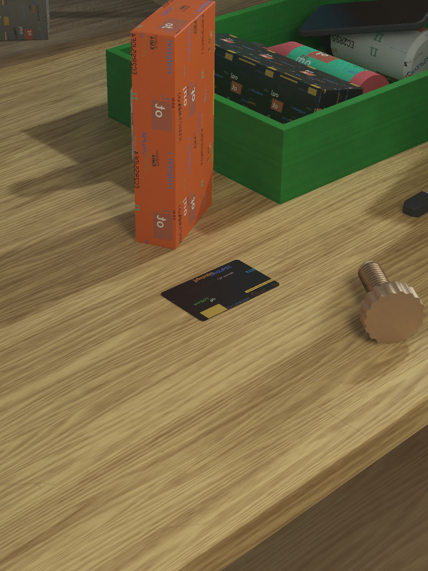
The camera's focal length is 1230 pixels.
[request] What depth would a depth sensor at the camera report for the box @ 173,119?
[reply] 1002 mm
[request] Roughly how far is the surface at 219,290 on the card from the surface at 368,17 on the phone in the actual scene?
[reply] 472 mm
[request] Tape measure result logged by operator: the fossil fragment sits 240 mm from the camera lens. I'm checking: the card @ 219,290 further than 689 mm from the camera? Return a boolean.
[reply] true
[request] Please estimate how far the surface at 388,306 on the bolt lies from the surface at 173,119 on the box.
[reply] 236 mm
